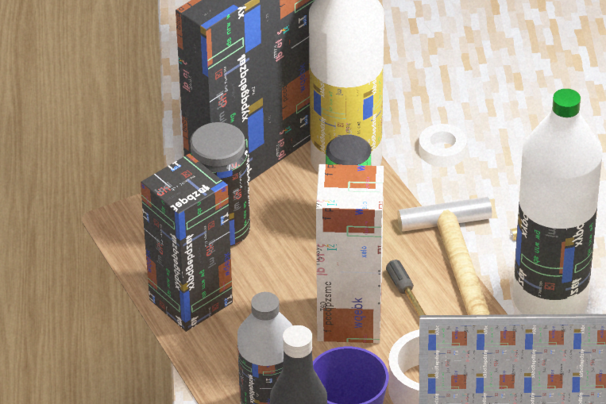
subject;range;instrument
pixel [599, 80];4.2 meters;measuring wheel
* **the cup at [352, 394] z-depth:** 3.7 meters
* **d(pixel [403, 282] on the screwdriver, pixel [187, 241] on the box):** 0.4 meters
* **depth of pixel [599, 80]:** 4.2 meters
